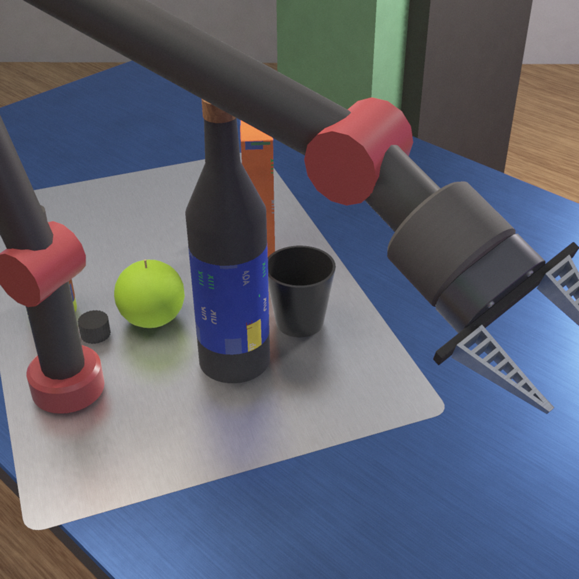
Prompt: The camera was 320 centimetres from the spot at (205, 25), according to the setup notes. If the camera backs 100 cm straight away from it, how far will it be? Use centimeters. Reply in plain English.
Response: That would be 420 cm.

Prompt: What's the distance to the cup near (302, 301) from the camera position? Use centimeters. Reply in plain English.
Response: Depth: 91.2 cm.

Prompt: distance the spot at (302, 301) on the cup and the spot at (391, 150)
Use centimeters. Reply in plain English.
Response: Straight line: 34.2 cm.

